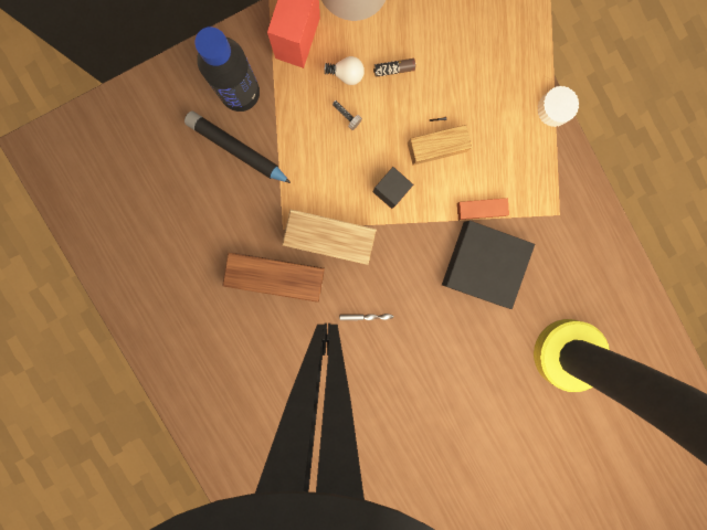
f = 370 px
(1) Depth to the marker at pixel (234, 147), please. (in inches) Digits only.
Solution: 17.3
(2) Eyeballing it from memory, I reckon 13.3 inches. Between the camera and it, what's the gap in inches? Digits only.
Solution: 17.3
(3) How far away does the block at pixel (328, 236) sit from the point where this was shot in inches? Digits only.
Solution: 16.6
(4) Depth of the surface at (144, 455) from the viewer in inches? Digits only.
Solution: 49.1
